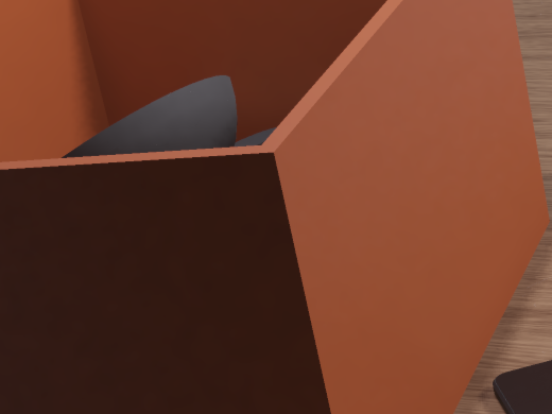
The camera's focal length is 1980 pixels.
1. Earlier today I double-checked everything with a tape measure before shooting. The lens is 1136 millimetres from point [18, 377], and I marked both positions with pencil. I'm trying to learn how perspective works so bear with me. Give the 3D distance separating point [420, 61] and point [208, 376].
274 millimetres
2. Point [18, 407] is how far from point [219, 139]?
229 millimetres
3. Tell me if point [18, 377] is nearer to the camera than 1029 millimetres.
No
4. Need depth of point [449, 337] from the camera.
1272 millimetres
